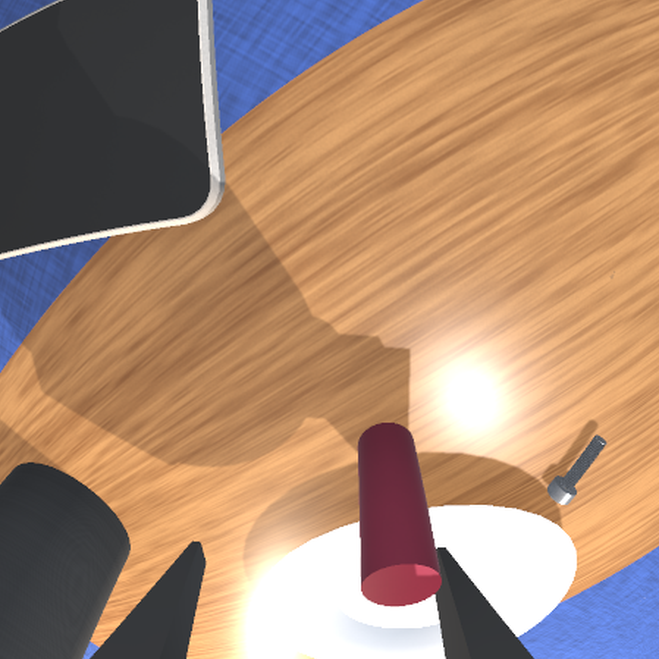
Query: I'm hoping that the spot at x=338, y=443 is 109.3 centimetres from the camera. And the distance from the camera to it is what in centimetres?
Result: 13.6
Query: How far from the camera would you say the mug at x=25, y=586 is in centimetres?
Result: 10
